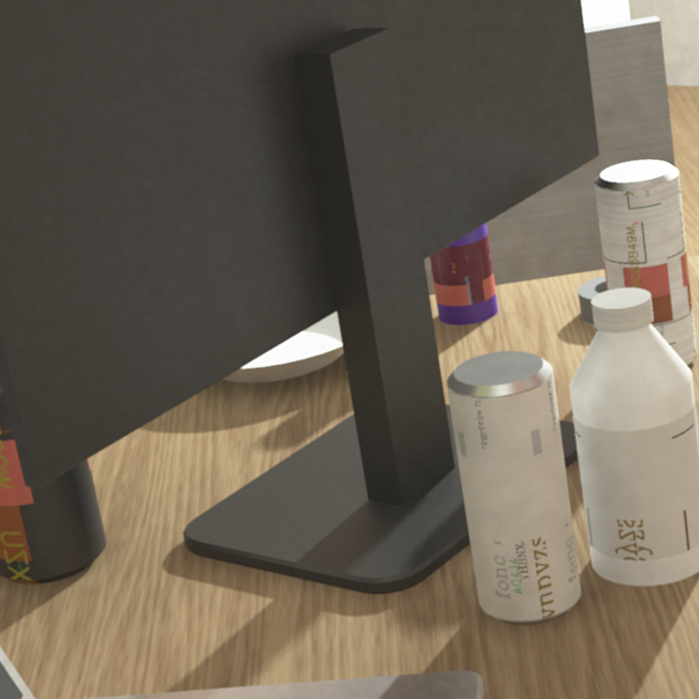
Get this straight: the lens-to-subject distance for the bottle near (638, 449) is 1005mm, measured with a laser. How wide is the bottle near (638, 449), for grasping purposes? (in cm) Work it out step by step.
Distance = 100.5 cm (as stated)
Endpoints: (577, 443), (697, 430)
Span in the image = sqrt((697 - 577)**2 + (443 - 430)**2) = 121 px
Focal length ~ 1950 px
Physical span = distance * span in the image / focal length = 100.5 * 121 / 1950 = 6.2 cm
